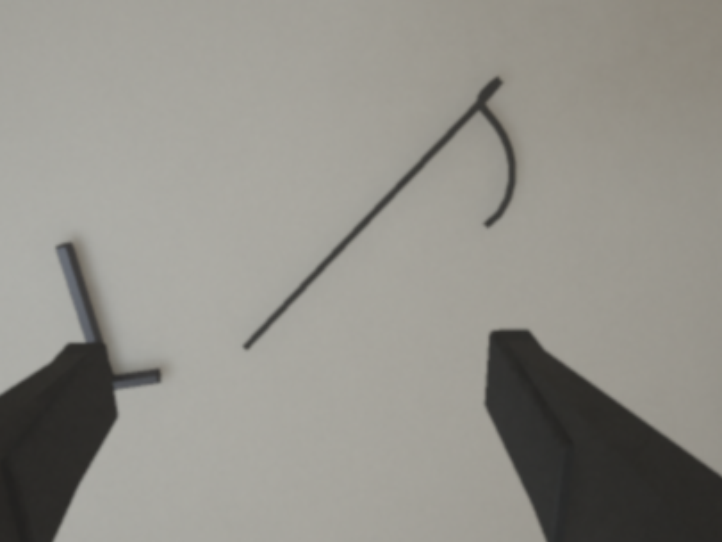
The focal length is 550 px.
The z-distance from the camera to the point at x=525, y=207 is 11 inches.
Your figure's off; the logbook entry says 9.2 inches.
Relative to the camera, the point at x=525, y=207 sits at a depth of 9.2 inches.
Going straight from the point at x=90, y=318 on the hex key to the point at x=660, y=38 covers 10 inches.
